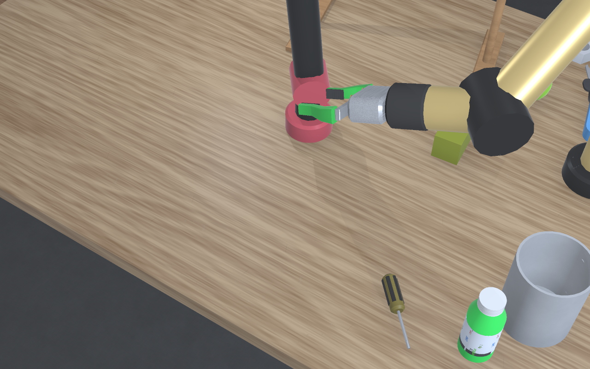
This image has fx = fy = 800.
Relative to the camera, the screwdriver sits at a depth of 0.977 m.
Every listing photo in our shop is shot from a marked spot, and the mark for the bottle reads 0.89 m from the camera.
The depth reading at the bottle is 0.89 m.
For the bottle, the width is 0.042 m.
